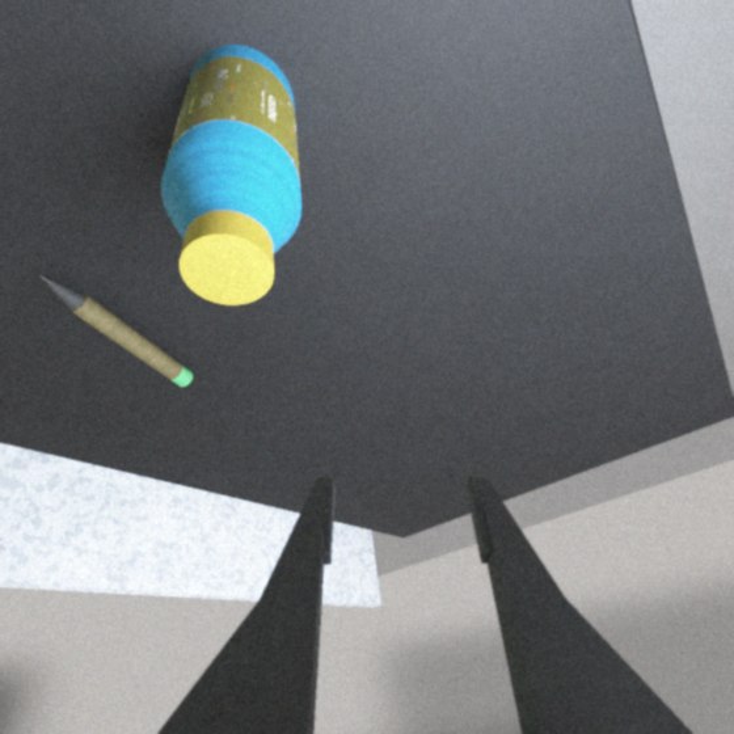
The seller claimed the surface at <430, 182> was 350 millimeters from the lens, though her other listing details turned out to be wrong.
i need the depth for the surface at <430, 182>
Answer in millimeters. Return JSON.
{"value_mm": 273}
